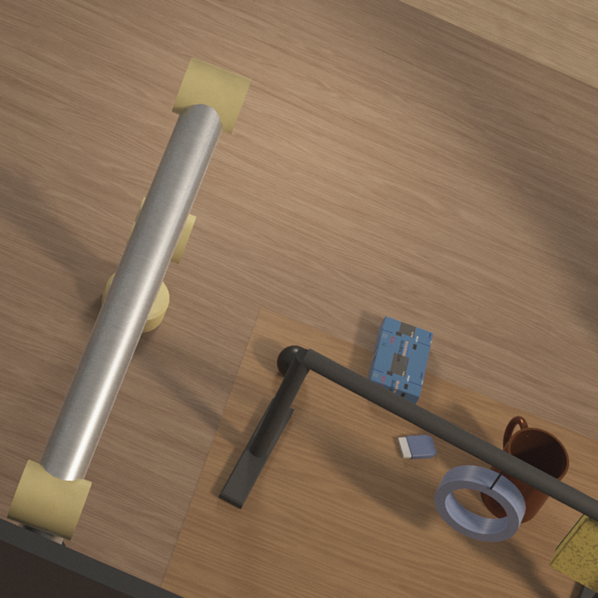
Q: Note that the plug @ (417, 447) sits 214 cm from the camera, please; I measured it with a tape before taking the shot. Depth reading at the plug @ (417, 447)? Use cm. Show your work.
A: Depth ≈ 214.0 cm (from the question)
No estimate is needed, so the answer is 214.0 cm.
